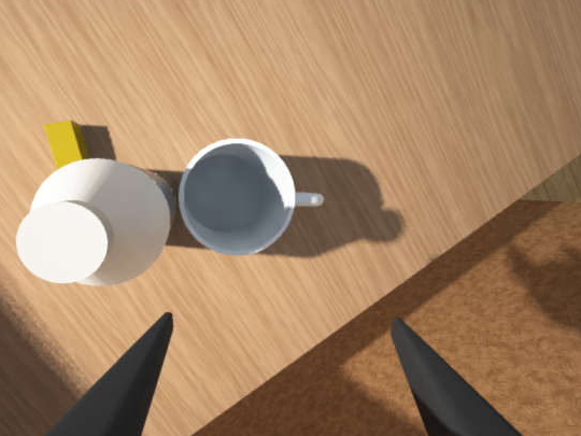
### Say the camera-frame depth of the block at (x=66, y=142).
0.291 meters

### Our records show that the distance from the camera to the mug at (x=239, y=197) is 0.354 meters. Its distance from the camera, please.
0.354 meters

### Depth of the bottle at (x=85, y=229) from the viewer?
0.132 meters

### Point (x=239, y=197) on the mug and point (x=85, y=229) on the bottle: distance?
0.225 meters

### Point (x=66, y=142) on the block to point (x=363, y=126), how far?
0.274 meters

